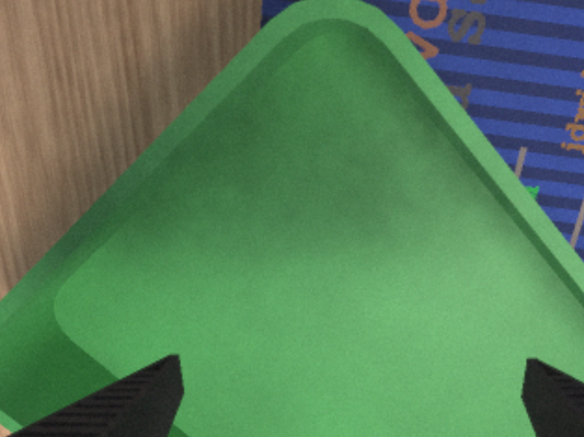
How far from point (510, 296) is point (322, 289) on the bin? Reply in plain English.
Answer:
The direct distance between point (322, 289) on the bin and point (510, 296) works out to 86 mm.
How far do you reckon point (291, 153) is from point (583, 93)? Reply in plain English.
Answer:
Going straight from point (291, 153) to point (583, 93) covers 120 mm.
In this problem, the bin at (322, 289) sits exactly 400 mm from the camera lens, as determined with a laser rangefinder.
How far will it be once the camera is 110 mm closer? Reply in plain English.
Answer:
It works out to 290 mm.
